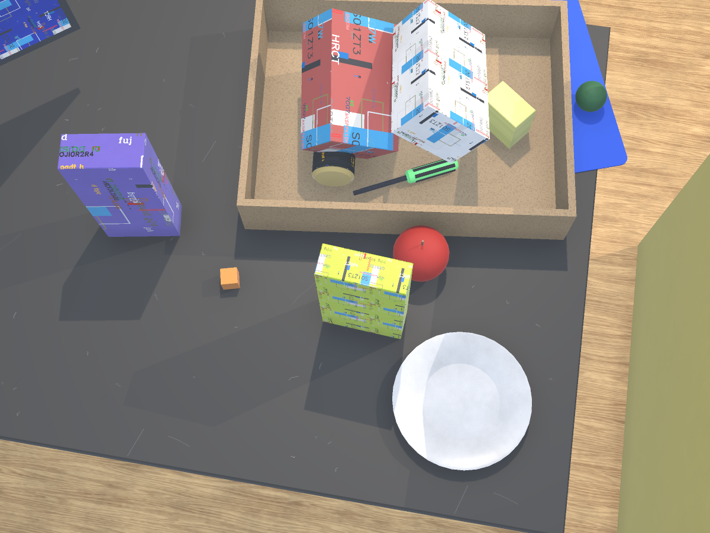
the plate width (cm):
16
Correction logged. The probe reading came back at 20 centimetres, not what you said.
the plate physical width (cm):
20
